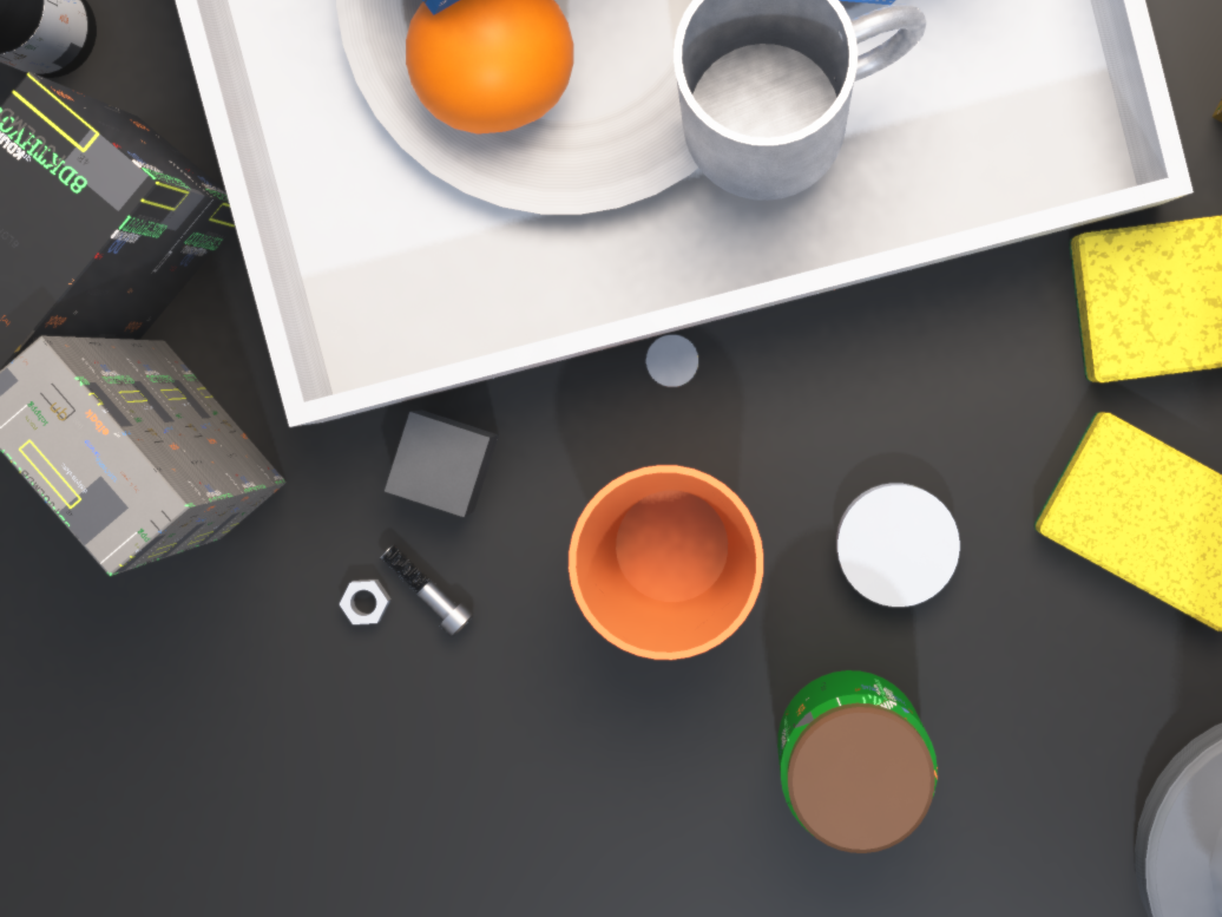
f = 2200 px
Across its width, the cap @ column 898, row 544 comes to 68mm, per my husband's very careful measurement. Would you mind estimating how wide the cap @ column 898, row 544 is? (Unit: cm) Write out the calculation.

Physical size = 6.8 cm, as given
Answer: 6.8 cm
